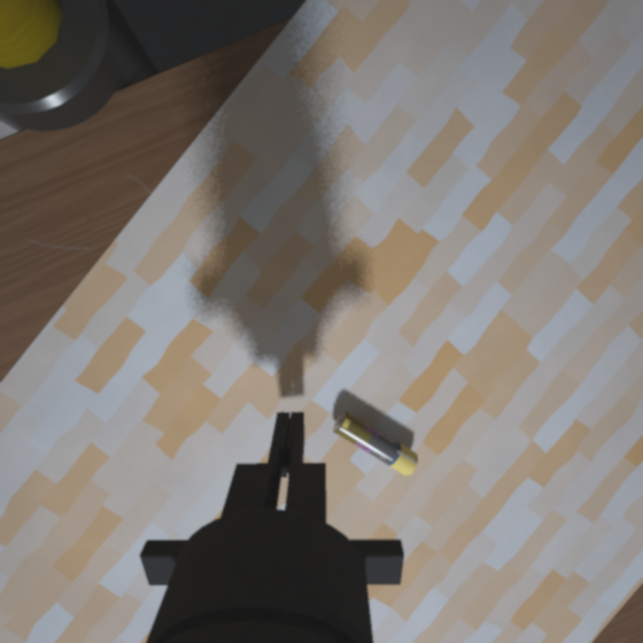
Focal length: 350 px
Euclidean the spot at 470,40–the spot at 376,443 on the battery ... 23 cm
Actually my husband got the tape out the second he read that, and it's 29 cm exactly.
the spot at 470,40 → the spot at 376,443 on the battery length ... 29 cm
